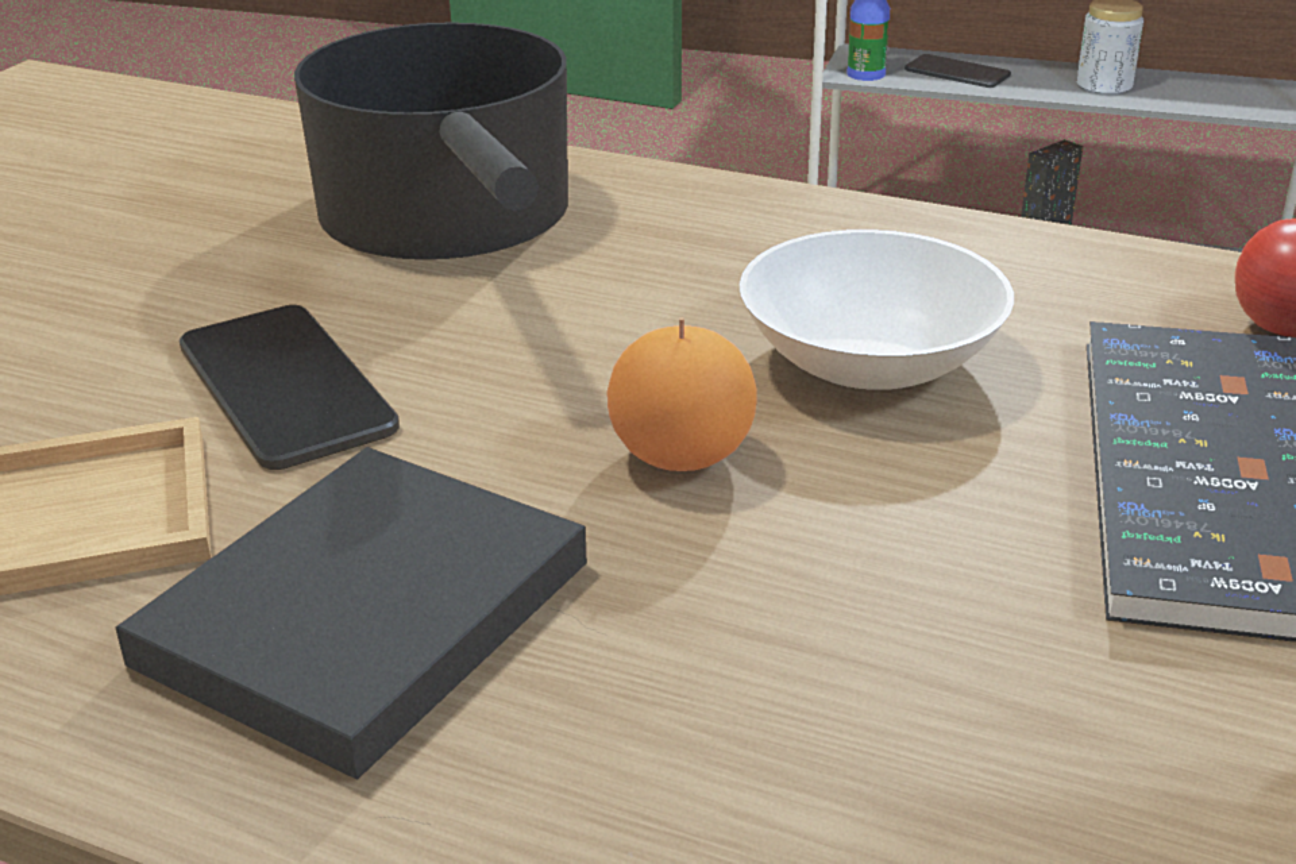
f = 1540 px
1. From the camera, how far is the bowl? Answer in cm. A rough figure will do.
87 cm
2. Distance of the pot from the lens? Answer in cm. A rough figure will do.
91 cm
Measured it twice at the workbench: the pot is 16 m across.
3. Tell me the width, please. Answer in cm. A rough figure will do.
About 16 cm, going by the photo. Is 16 m a typo?
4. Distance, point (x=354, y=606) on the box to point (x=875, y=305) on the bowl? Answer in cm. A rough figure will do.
38 cm
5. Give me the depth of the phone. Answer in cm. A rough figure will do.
81 cm
